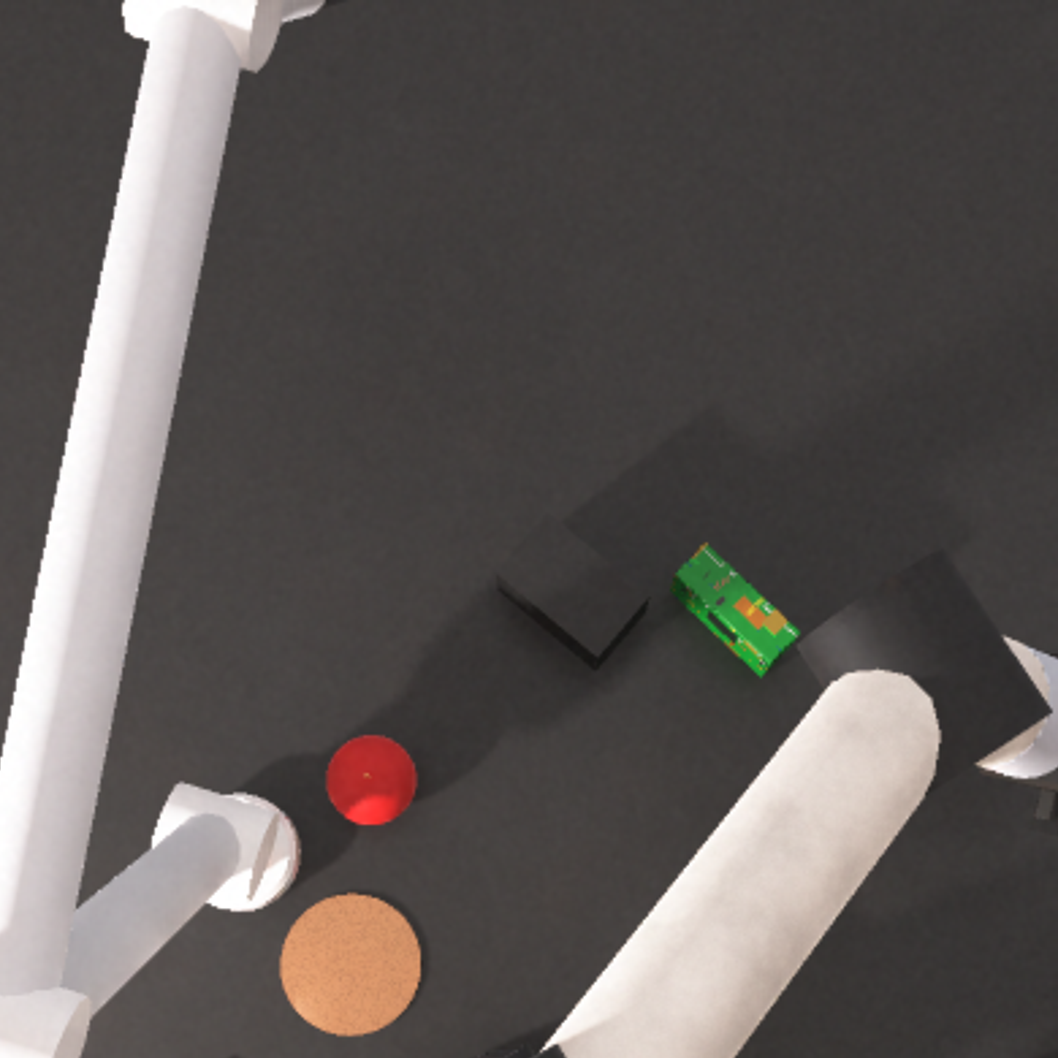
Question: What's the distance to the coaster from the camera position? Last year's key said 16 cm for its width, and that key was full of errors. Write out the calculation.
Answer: Real size ≈ 9.3 cm
Edges: (280, 965), (419, 965)
Size in the image = 419 - 280 = 139 px
Focal length ≈ 2220 px
Distance from the camera = focal length · real size / size in the image = 2220 · 9.3 / 139 = 148.5 cm
